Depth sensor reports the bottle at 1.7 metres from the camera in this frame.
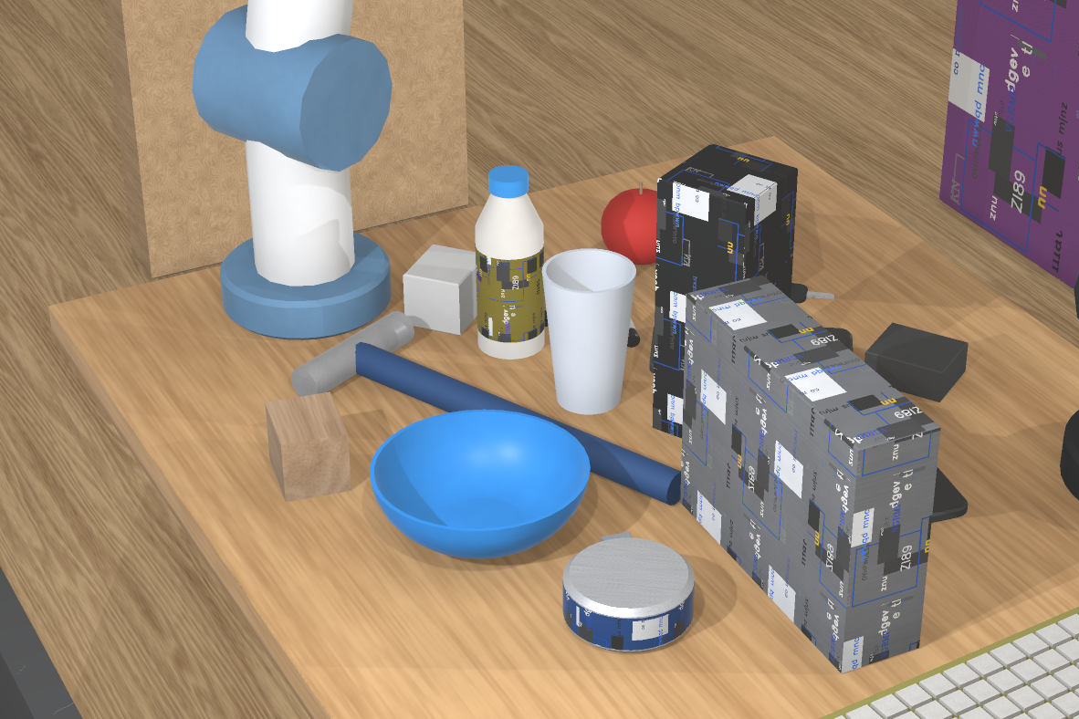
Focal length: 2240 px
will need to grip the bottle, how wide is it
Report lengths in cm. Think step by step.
Depth = 170.0 cm (from the question)
Endpoints: (476, 262), (543, 261)
Size in the image = sqrt((543 - 476)^2 + (262 - 261)^2) = 67 px
Physical size = depth * size in the image / focal length = 170.0 * 67 / 2240 = 5.1 cm
